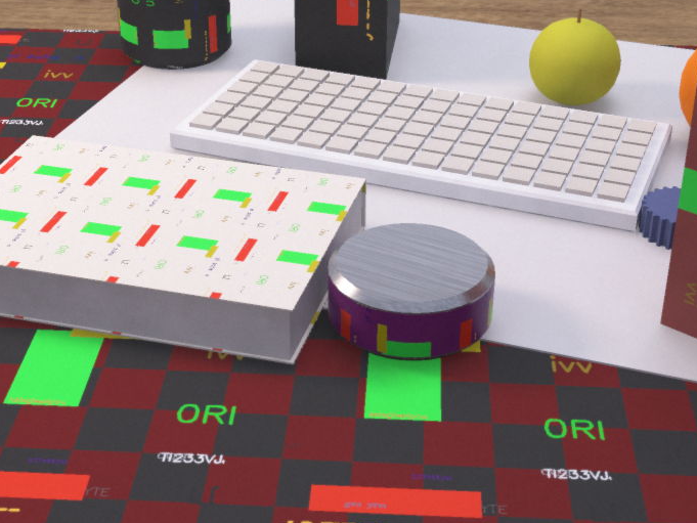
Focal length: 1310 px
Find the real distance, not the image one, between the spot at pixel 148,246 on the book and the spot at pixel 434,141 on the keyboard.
~0.223 m
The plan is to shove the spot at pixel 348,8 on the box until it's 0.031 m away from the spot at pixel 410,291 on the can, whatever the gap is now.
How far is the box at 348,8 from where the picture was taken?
~0.917 m
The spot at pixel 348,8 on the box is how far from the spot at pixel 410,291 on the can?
~0.339 m
